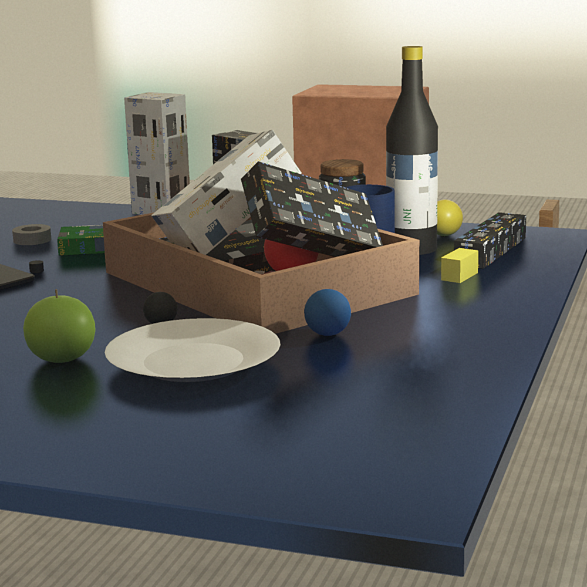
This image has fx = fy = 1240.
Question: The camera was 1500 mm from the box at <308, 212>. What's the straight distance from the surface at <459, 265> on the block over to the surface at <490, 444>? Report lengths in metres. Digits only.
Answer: 0.51

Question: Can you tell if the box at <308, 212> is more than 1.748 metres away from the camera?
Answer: No.

